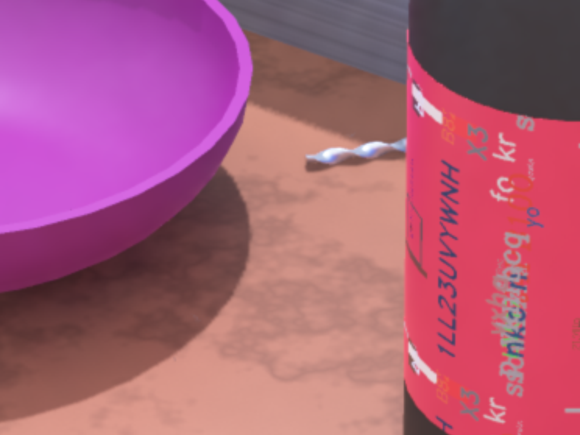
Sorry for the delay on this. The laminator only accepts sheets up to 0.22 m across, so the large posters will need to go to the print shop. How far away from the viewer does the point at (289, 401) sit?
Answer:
0.606 m, roughly.
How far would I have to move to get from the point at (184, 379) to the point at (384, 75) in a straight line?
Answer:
About 0.139 m, straight-line.
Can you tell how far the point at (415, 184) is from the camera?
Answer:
I'd say 0.513 m.
